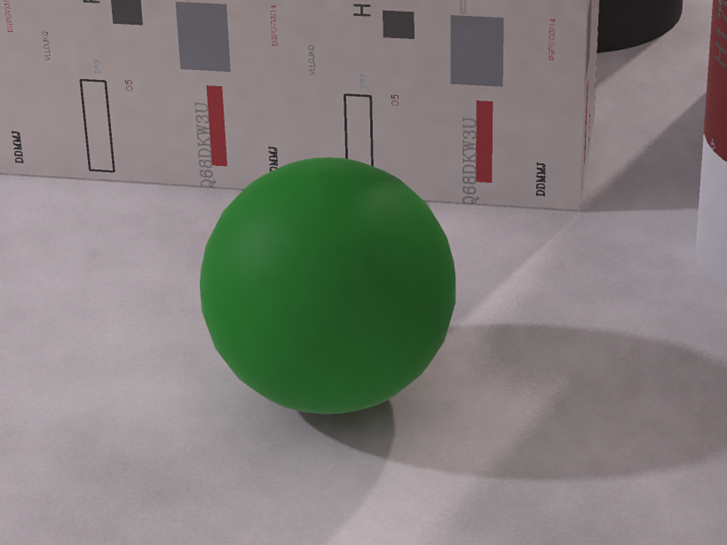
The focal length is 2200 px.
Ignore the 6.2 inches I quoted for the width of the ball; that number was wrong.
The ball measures 2.6 inches across.
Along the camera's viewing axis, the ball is 21.2 inches out.
